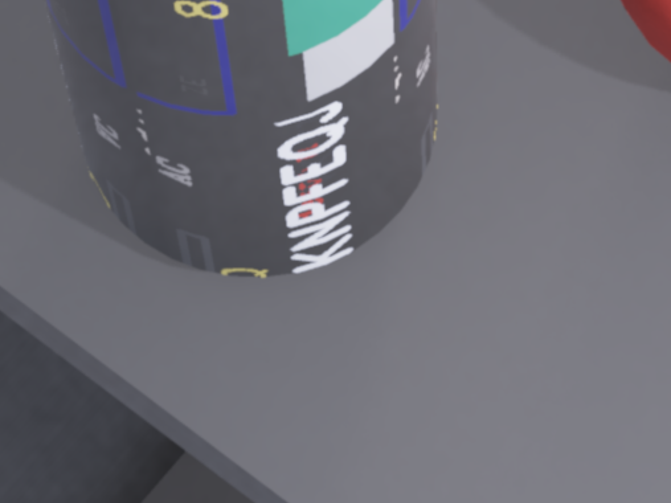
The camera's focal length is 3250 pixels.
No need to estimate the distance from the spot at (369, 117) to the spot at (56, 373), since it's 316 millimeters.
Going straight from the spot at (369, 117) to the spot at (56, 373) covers 316 millimeters.
